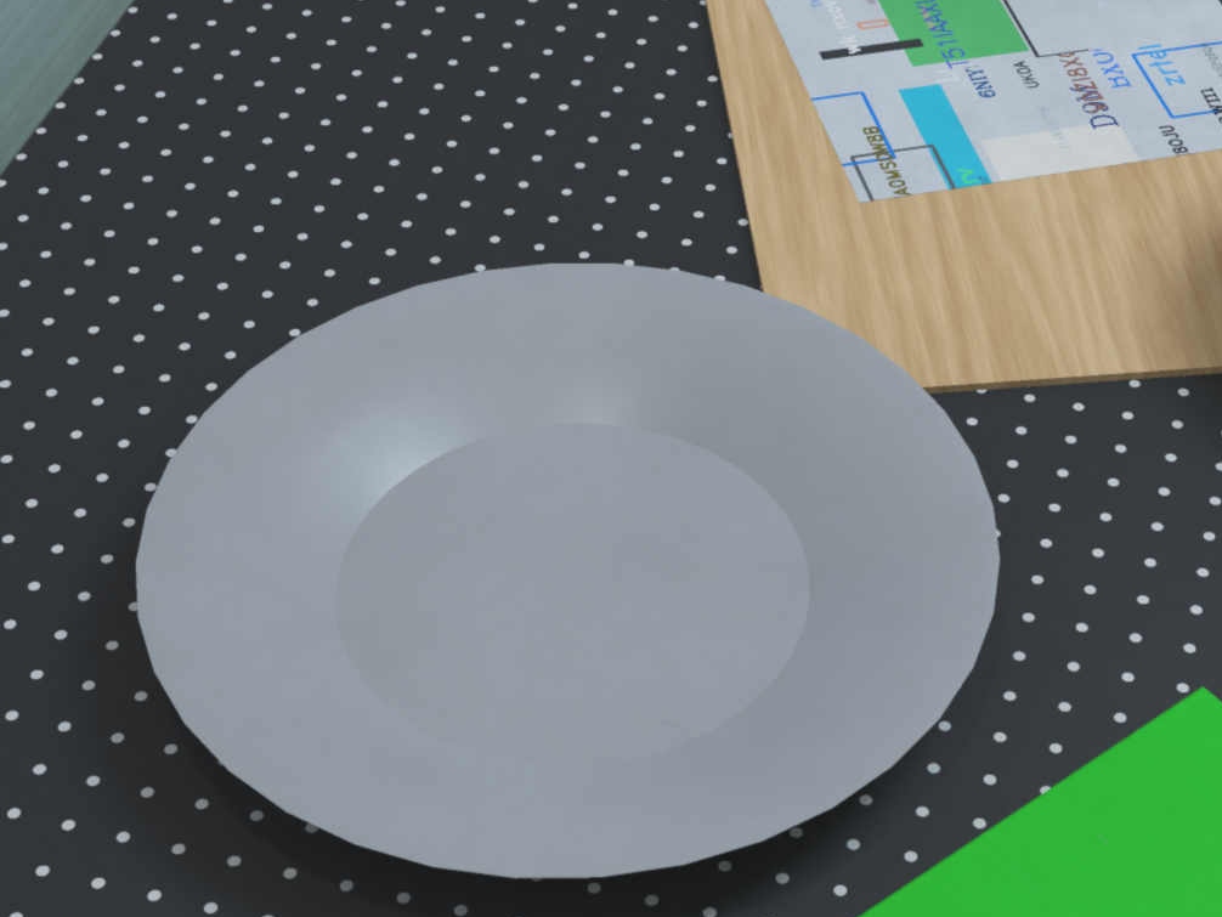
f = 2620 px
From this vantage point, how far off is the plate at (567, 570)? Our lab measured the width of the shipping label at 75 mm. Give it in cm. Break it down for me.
Real size ≈ 15.8 cm
Edges: (136, 570), (997, 570)
Size in the image = 997 − 136 = 861 px
Depth = focal length × real size / size in the image = 2620 × 15.8 / 861 = 48.1 cm
